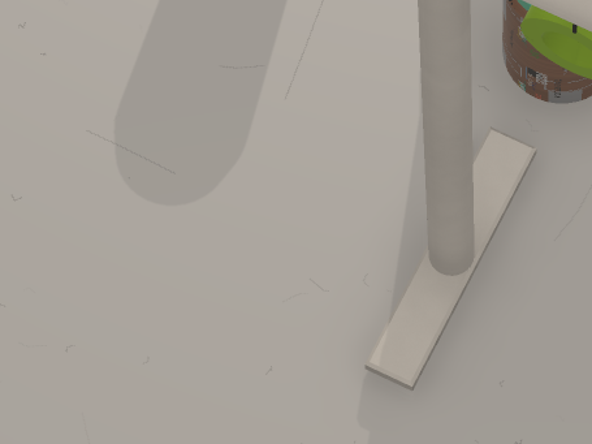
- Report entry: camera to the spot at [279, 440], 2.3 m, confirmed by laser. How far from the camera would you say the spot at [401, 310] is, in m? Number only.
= 2.31
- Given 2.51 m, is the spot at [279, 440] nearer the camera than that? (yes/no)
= Yes.
